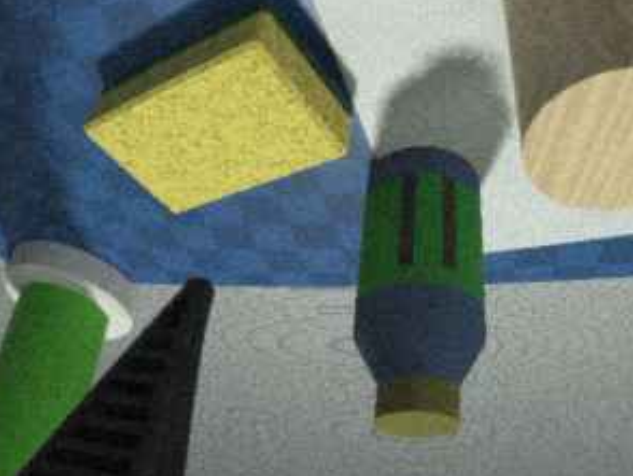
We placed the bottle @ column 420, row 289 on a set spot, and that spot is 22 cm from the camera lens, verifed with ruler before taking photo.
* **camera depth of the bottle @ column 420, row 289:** 22 cm.
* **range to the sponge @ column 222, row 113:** 22.3 cm.
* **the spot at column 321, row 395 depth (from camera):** 281.5 cm.
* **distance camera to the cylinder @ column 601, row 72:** 12.6 cm.
